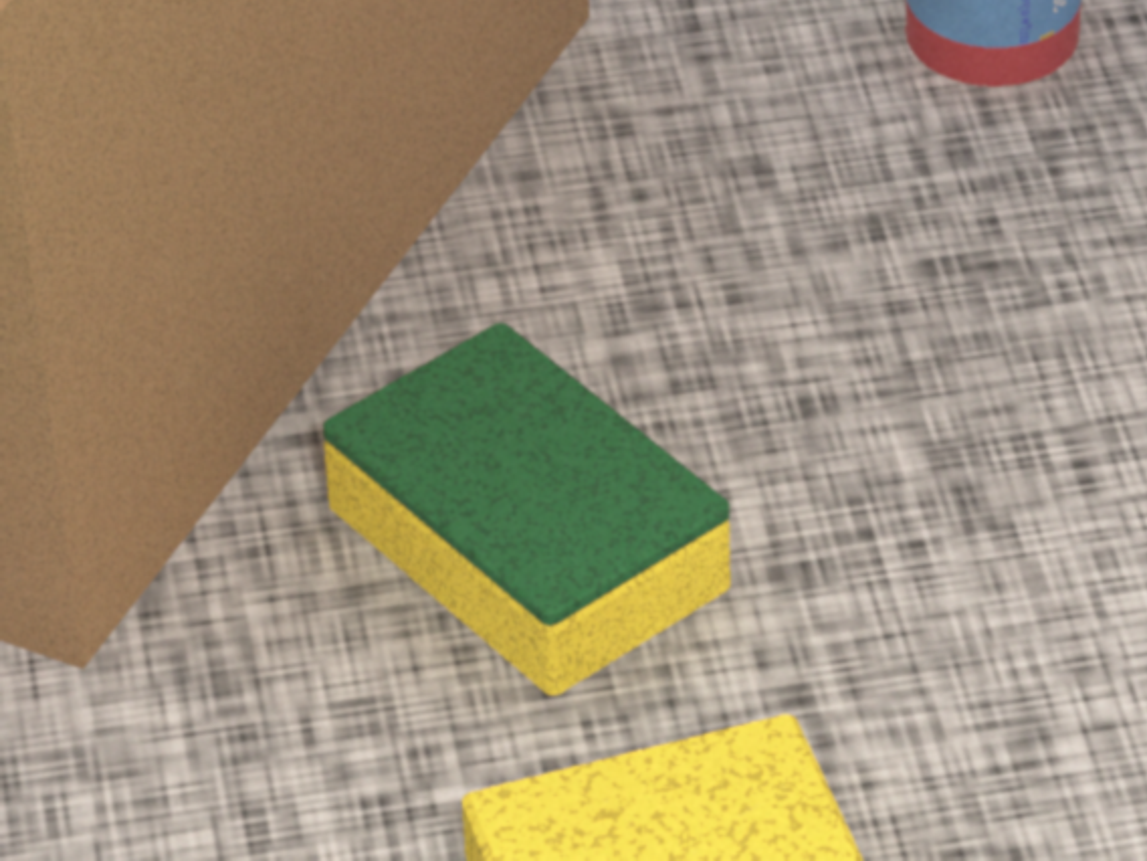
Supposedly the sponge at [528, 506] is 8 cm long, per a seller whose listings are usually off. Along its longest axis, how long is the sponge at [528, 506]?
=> Roughly 10 cm
